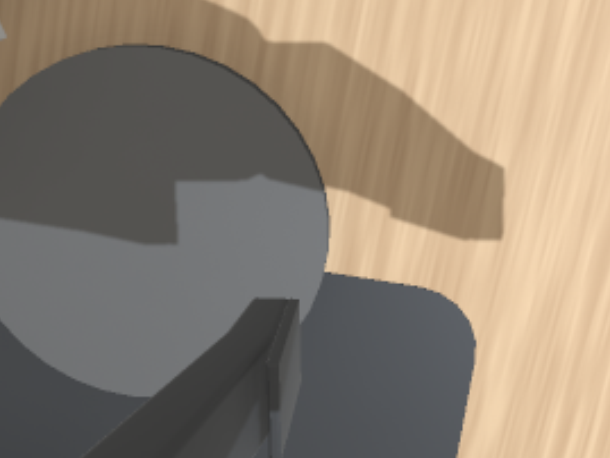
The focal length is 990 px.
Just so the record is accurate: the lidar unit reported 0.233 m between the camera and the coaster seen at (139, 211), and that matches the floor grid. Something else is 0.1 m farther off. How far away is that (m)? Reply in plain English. That would be 0.333 m.
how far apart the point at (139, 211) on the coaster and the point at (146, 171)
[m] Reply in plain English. Straight line: 0.01 m.
